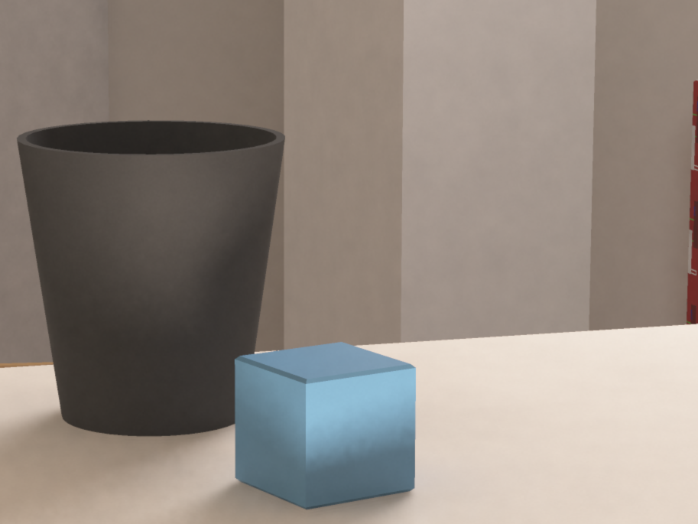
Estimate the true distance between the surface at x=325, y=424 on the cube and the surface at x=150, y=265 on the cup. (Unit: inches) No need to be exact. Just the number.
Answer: 4
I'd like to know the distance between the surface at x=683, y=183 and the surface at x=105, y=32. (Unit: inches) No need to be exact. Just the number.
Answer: 51
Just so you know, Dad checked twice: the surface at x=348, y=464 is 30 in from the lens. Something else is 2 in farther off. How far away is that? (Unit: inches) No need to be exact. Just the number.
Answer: 32
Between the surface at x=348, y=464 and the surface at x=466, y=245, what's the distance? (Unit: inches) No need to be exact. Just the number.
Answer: 101
